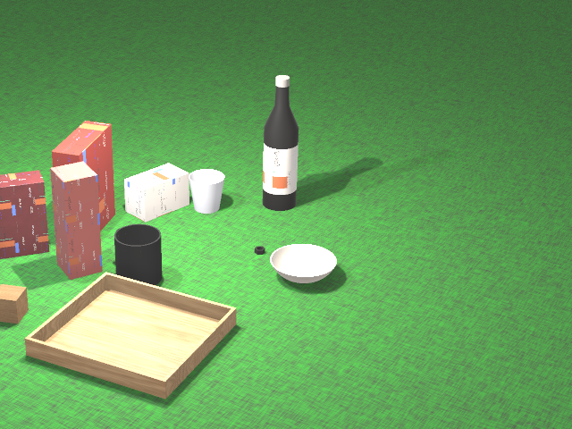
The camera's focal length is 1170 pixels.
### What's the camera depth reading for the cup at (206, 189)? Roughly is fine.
roughly 2.5 m

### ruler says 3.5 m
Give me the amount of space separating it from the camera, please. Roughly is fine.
3.5 m

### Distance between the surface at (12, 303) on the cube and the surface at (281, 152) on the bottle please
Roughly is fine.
roughly 1 m

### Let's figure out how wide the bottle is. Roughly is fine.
roughly 0.1 m

